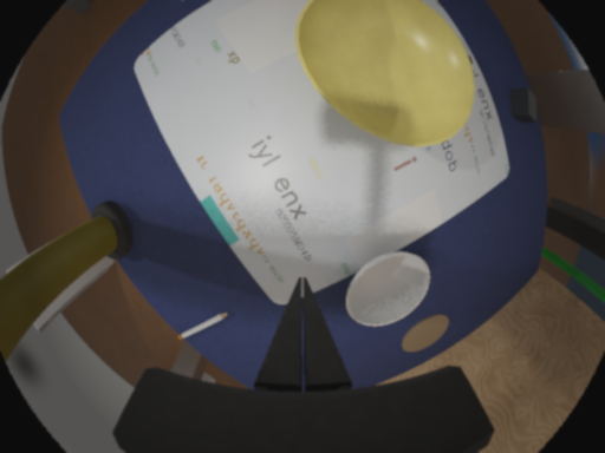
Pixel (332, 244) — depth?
About 22.9 cm.

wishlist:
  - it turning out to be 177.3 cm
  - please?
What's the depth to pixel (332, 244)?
Maybe 22.9 cm.

